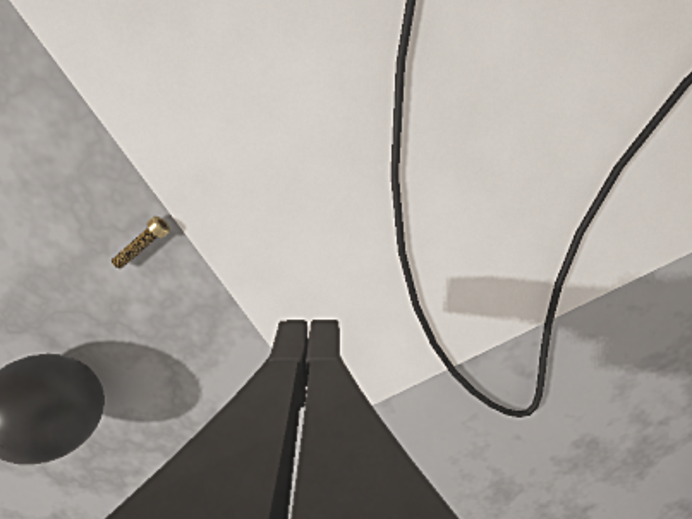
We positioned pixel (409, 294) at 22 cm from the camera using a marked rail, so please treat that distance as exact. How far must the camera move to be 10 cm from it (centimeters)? 12 cm
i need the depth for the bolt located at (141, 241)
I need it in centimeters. Around 19.9 cm
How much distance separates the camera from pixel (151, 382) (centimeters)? Around 23.3 cm
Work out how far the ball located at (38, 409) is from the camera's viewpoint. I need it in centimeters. Around 17.9 cm
